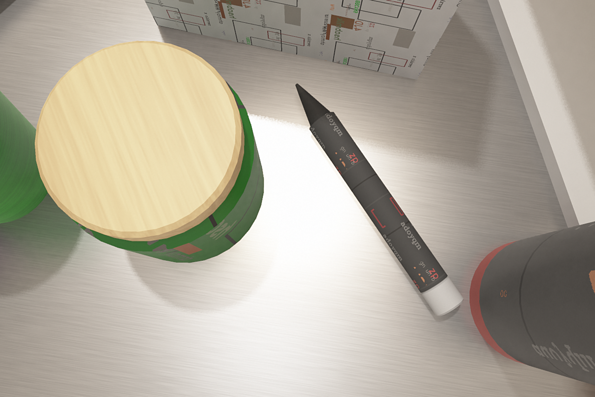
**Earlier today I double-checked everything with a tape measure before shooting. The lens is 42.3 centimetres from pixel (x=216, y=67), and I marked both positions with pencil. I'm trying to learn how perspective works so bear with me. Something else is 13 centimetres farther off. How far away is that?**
55.3 centimetres

